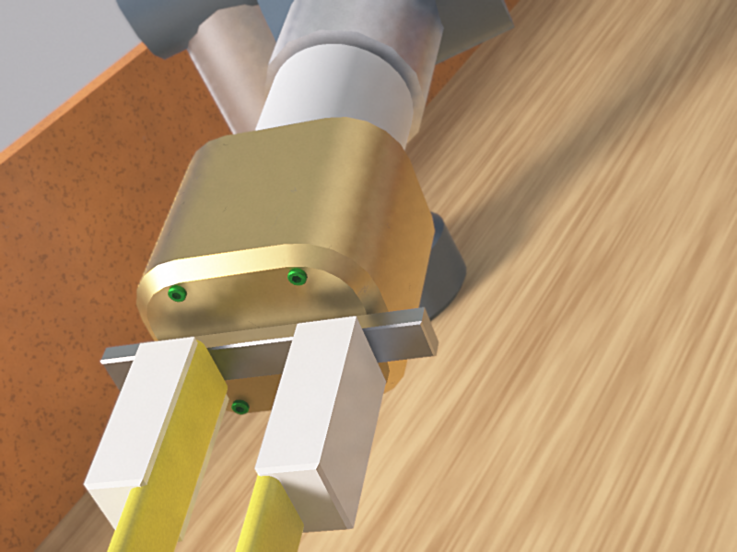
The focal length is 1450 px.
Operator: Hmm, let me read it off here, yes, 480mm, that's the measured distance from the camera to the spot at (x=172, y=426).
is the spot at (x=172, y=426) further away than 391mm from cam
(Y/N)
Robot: Y.
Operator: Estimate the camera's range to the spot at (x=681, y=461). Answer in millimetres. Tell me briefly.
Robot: Depth: 680mm.
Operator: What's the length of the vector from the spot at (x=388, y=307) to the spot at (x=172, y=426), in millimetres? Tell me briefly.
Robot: 84mm
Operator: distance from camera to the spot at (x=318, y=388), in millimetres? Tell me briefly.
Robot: The depth is 464mm.
